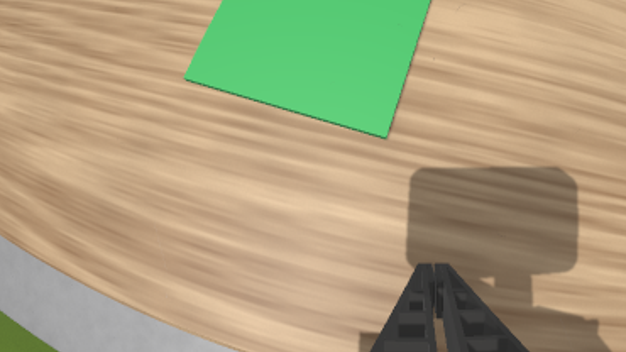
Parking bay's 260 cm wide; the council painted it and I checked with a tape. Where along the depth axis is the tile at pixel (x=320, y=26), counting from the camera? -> ~18.1 cm
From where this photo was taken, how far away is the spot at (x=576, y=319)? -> ~14.1 cm
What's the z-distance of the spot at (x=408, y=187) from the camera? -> ~16.4 cm
